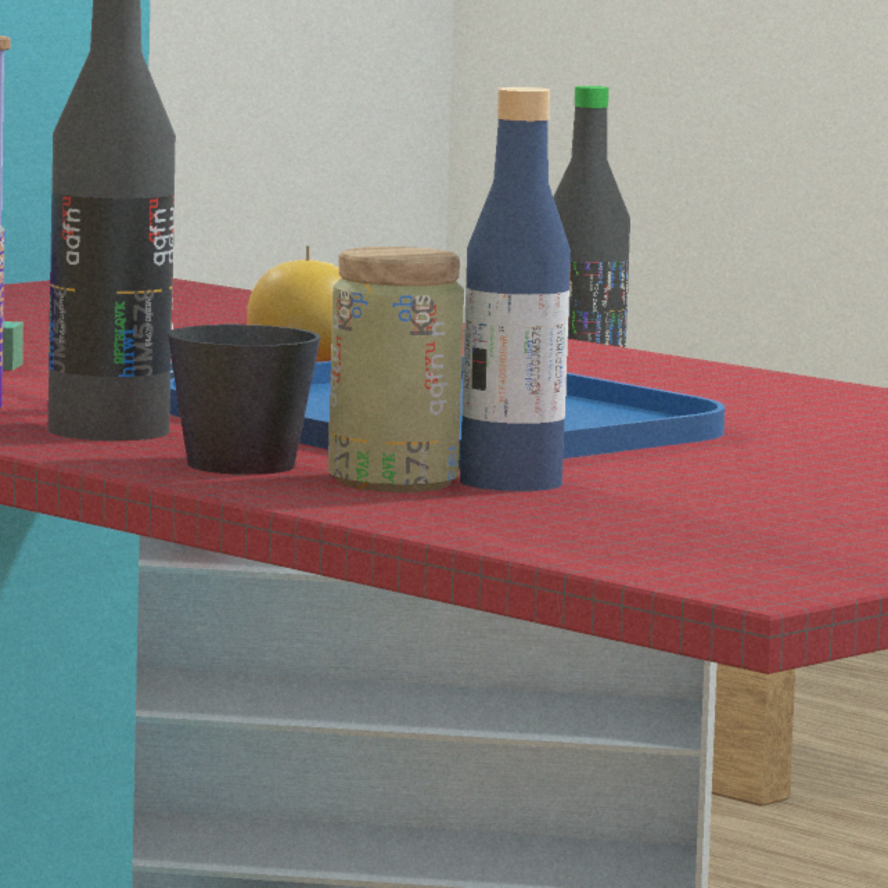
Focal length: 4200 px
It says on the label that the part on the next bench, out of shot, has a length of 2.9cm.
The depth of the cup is 246cm.
